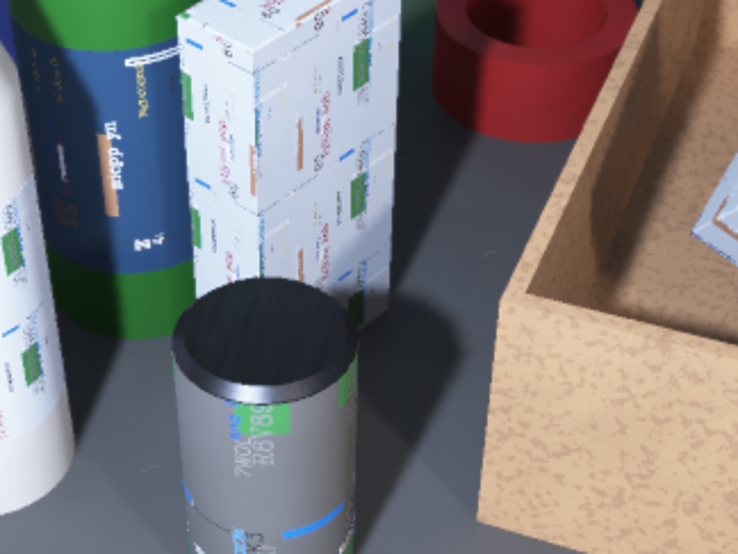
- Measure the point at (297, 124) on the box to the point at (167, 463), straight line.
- Roughly 6.2 in
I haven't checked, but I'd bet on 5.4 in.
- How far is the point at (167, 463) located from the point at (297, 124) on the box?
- Roughly 6.2 in
